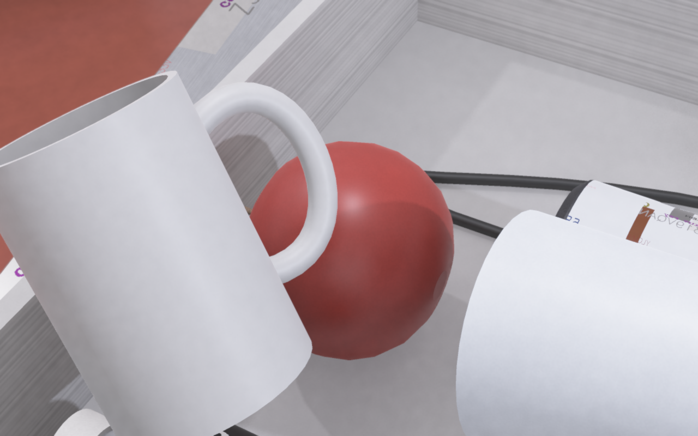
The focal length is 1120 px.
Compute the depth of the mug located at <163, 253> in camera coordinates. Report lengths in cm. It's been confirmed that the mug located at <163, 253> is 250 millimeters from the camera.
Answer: 25 centimetres
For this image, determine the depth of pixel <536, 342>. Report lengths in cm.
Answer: approximately 25.2 centimetres
